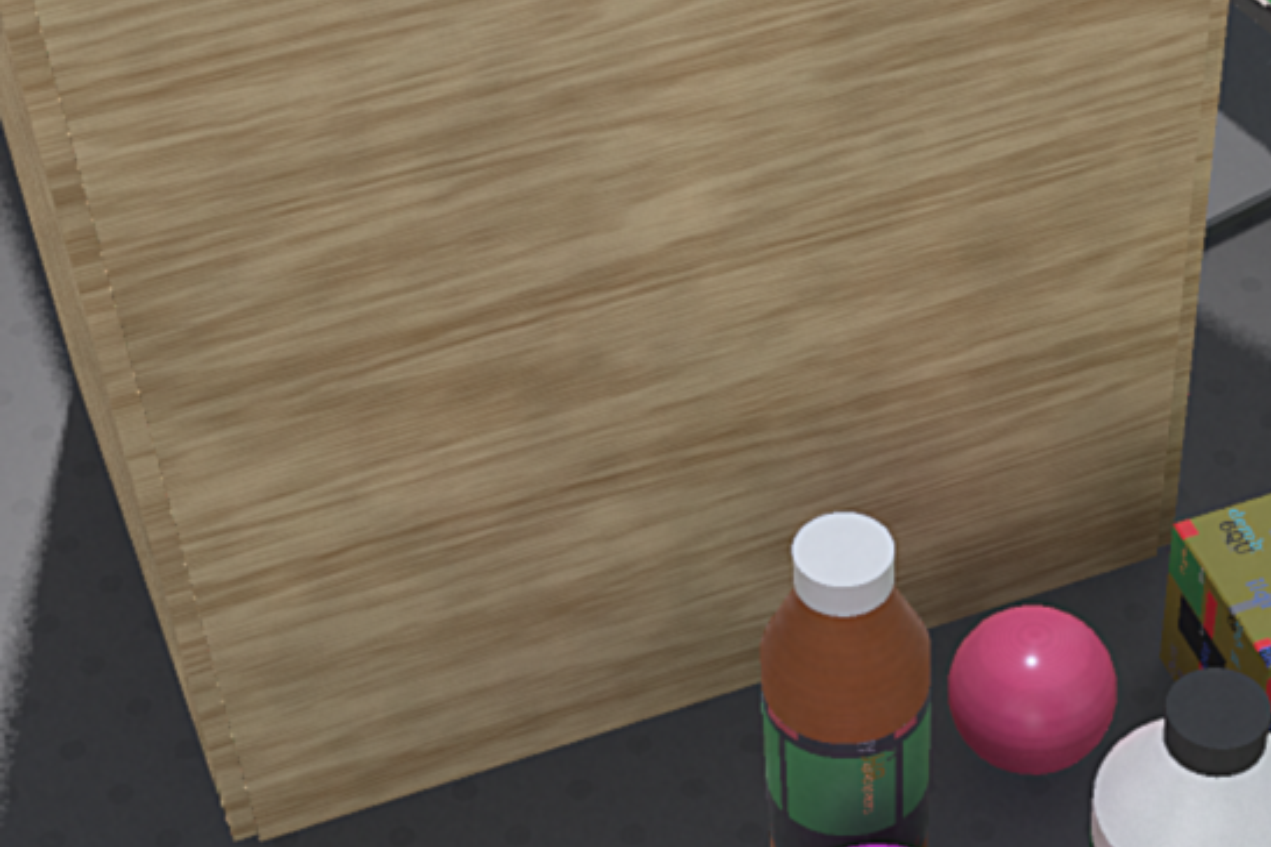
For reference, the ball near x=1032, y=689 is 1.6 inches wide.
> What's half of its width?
0.8 inches
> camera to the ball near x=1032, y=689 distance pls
27.1 inches
